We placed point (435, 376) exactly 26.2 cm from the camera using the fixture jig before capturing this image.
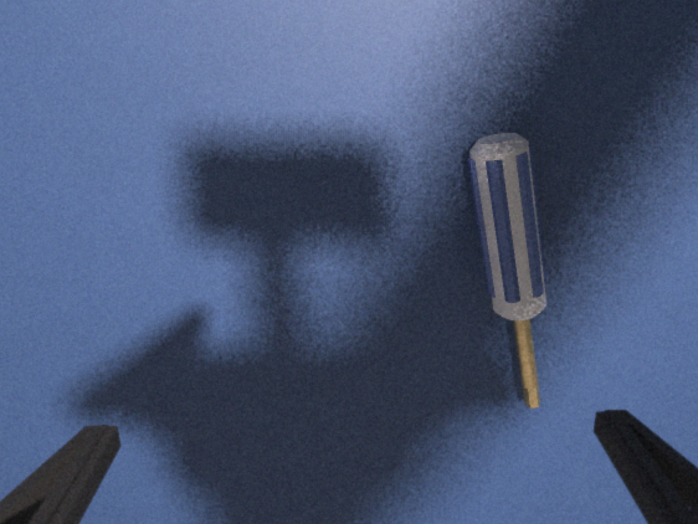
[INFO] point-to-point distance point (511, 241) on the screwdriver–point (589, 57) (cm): 6.9
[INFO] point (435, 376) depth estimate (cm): 26.2
